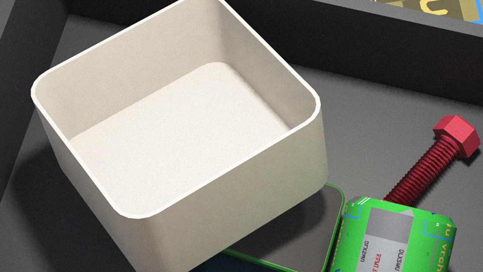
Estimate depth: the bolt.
87 centimetres
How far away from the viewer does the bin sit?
83.8 centimetres
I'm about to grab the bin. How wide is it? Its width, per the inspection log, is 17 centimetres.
17 centimetres
